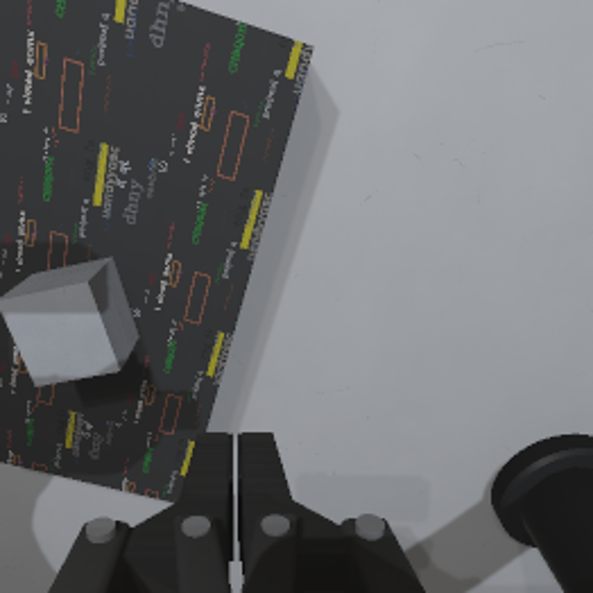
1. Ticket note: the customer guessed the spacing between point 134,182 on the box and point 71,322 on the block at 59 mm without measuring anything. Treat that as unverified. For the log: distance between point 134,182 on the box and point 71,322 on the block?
approximately 71 mm
